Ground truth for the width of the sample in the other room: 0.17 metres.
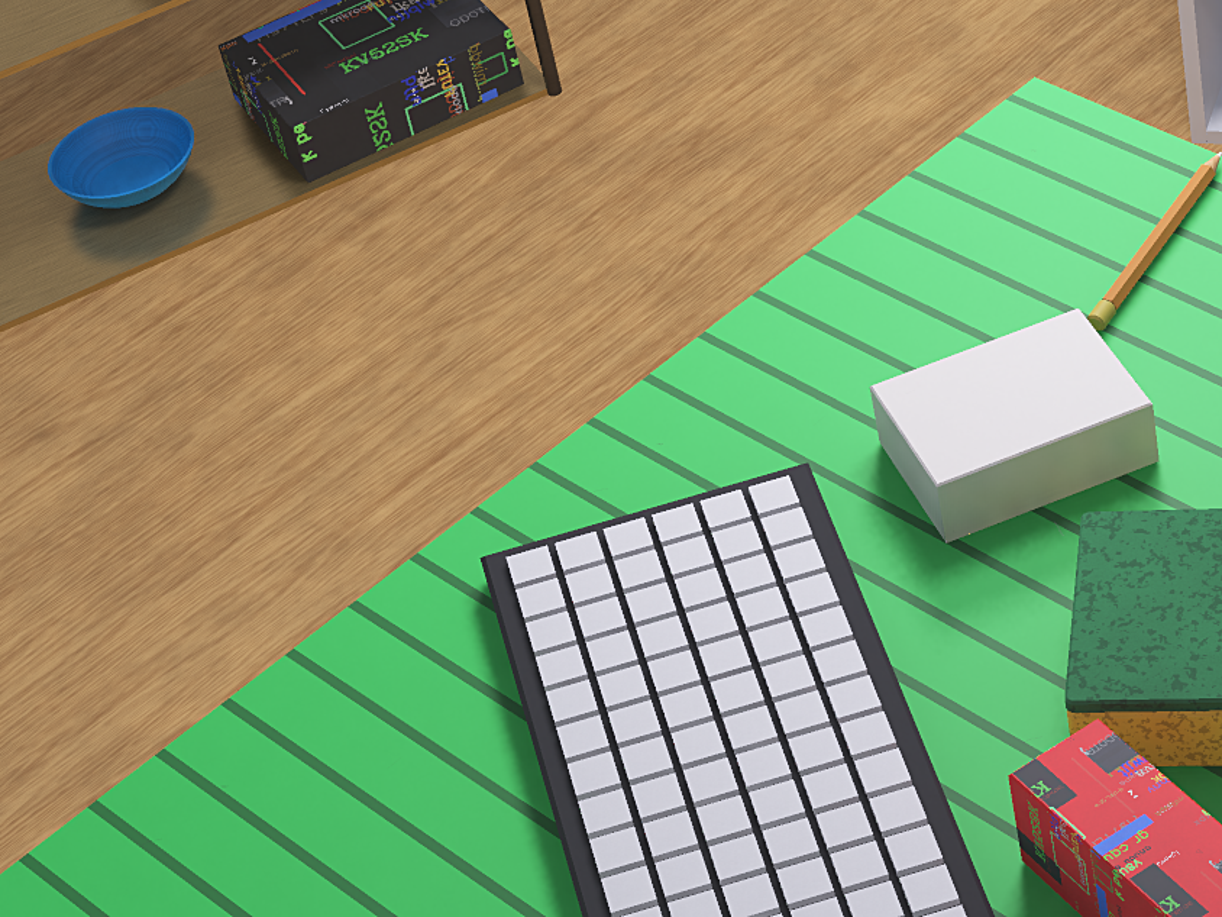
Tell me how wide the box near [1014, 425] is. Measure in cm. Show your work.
Depth ~ 132.9 cm
Opposite edges: (897, 468), (1133, 378)
Apparent span = sqrt((1133 - 897)**2 + (468 - 378)**2) = 253 px
Focal length ~ 3530 px
Real span = depth * apparent span / focal length = 132.9 * 253 / 3530 = 9.5 cm
